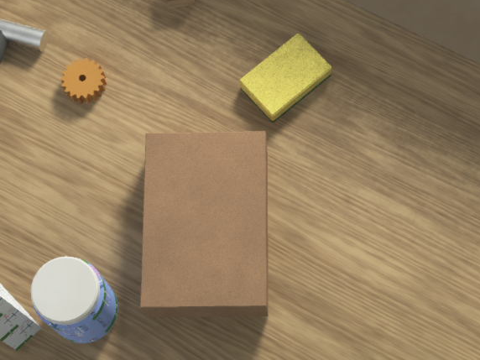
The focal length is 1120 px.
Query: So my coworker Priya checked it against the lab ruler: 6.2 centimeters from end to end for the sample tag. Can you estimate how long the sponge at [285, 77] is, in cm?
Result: Around 10 centimeters
